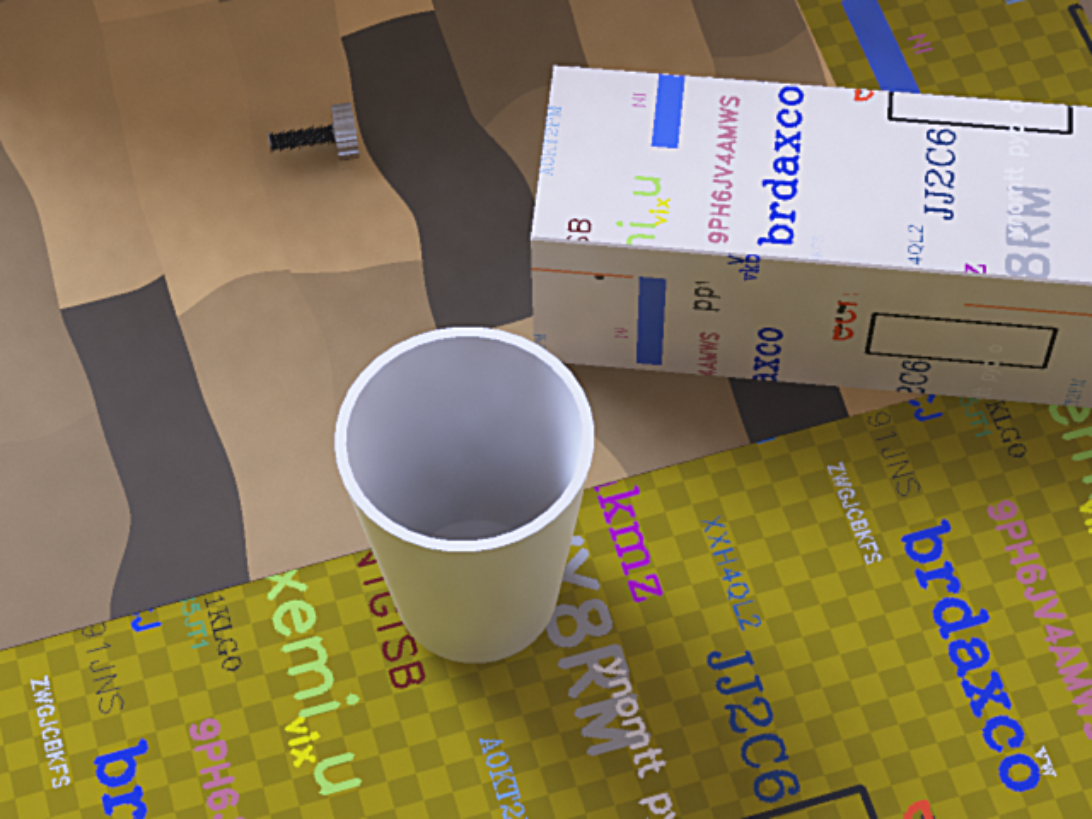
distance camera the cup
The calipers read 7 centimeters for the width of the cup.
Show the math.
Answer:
Real size ≈ 7.0 cm (from the question)
Edges: (338, 462), (575, 519)
Size in the image = sqrt((575 - 338)^2 + (519 - 462)^2) = 244 px
Focal length ≈ 2530 px
Distance = focal length * real size / size in the image = 2530 * 7.0 / 244 = 72.6 cm
